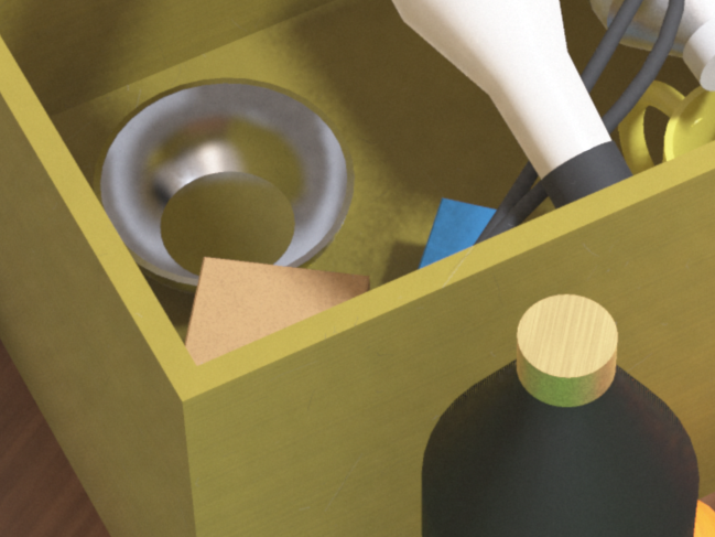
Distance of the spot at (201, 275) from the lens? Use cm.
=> It's 138.8 cm away.
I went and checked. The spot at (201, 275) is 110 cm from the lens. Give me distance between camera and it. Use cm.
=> It's 110 cm, as stated.
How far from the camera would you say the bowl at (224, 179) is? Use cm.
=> It's 118.1 cm away.
